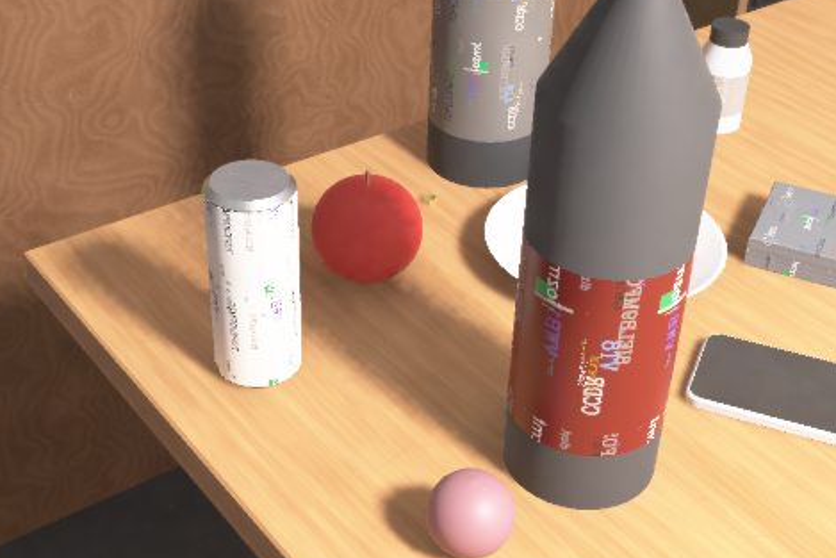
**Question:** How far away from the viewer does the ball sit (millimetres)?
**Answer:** 669 mm.

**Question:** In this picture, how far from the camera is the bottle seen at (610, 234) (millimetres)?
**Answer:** 624 mm.

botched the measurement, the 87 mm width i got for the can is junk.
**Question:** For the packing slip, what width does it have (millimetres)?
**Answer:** 51 mm.

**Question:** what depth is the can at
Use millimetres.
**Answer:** 750 mm.

